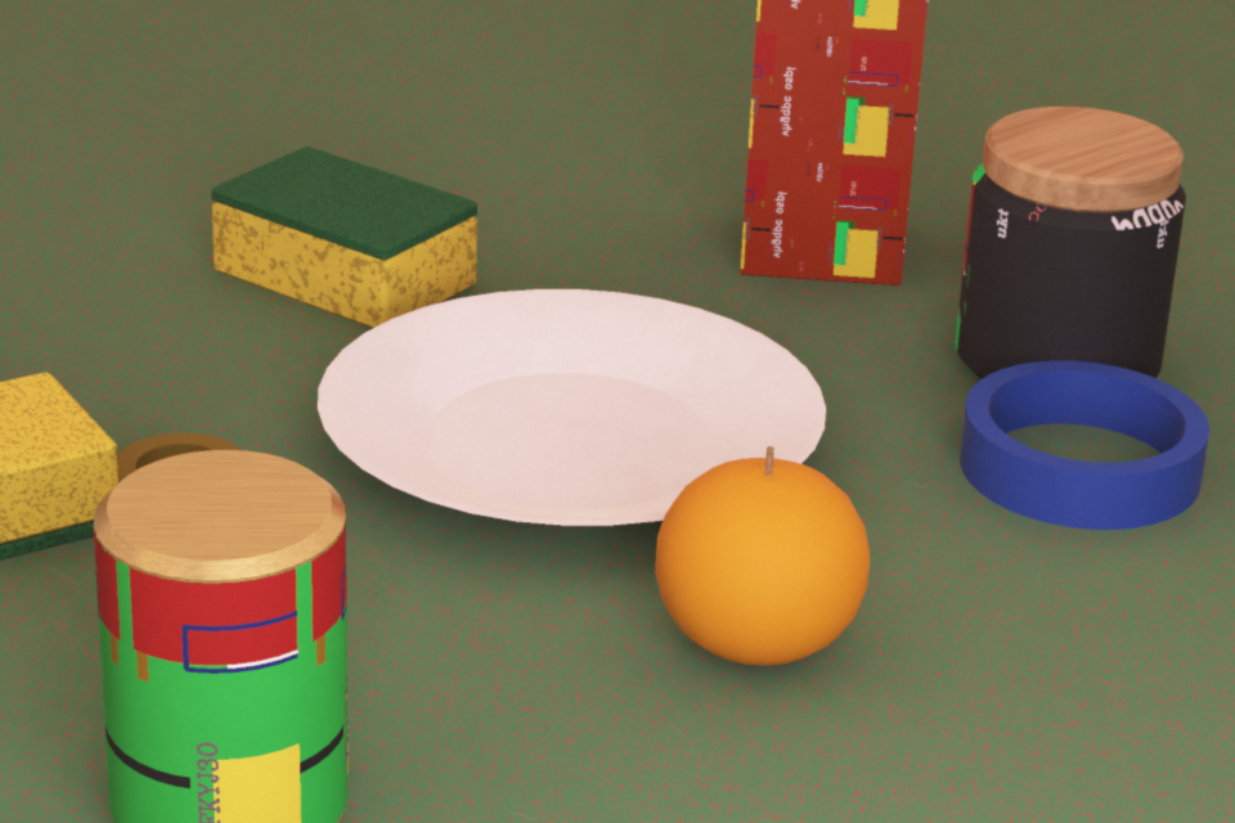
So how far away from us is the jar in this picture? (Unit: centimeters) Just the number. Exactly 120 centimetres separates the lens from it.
120

